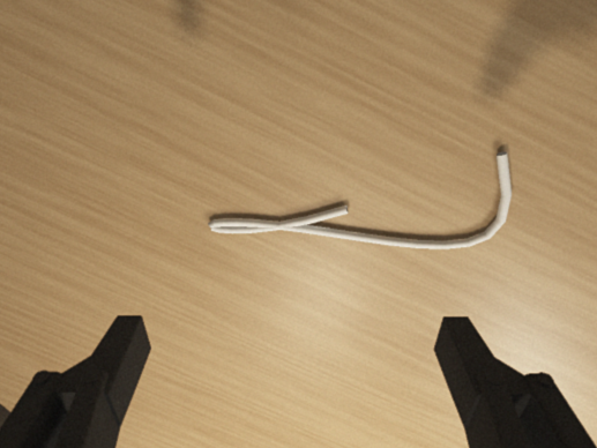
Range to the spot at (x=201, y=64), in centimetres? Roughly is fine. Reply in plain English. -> The depth of the spot at (x=201, y=64) is 19 cm.
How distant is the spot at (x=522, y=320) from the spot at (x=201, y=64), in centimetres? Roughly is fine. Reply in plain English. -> The vector from the spot at (x=201, y=64) to the spot at (x=522, y=320) has a length of 23 cm.
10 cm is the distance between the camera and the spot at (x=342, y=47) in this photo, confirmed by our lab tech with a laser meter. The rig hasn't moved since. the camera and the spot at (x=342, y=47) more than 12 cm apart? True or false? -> false
